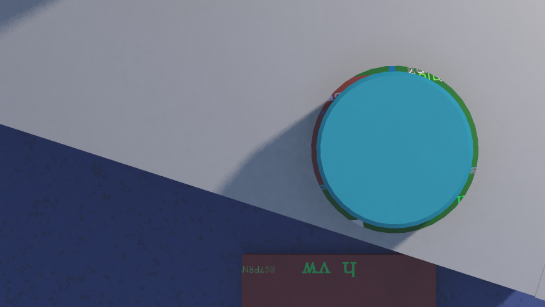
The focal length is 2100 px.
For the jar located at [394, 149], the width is 3.1 inches.
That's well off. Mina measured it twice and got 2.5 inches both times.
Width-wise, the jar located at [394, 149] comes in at 2.5 inches.
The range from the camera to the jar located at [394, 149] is 30.9 inches.
